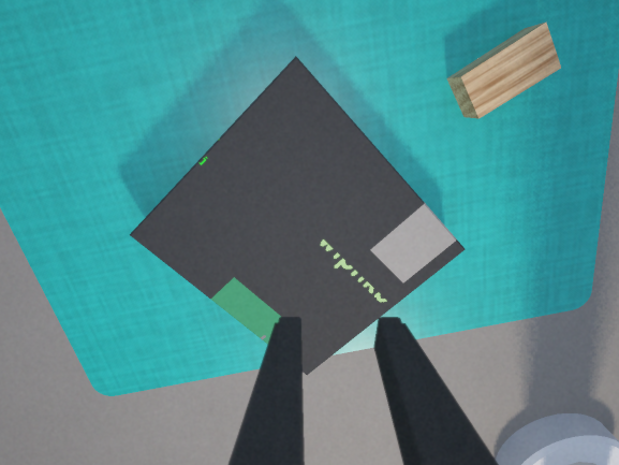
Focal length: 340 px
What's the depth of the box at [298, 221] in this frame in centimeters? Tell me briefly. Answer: The depth is 16.7 cm.
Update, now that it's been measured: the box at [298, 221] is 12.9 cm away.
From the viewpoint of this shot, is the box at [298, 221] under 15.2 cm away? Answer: Yes.
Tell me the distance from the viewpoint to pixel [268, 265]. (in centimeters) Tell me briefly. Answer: 13.5 cm.
